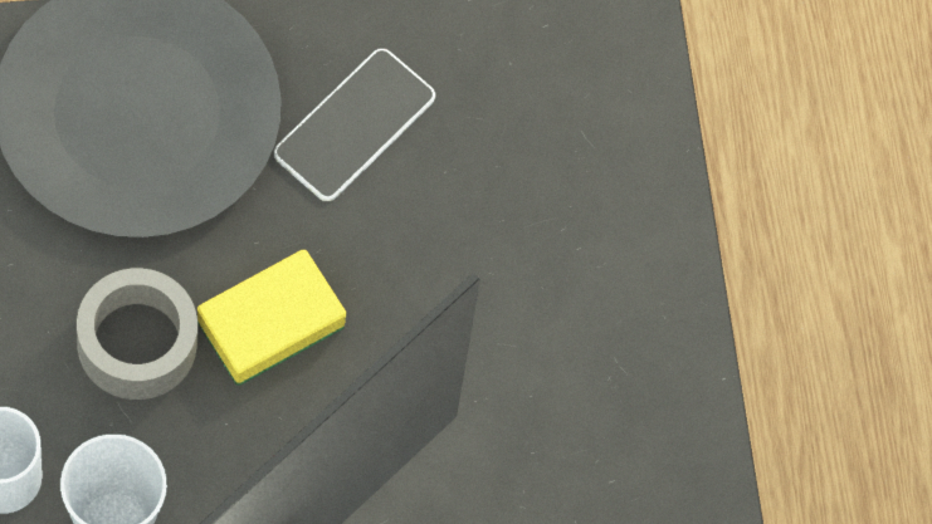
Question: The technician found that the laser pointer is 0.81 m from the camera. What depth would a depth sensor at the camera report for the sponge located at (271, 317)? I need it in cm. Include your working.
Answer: Physical span ≈ 11.8 cm
Edges: (214, 348), (329, 285)
Apparent span = √((329 - 214)² + (348 - 285)²) = 131 px
Focal length ≈ 4810 px
Depth = focal length · physical span / apparent span = 4810 · 11.8 / 131 = 433.3 cm
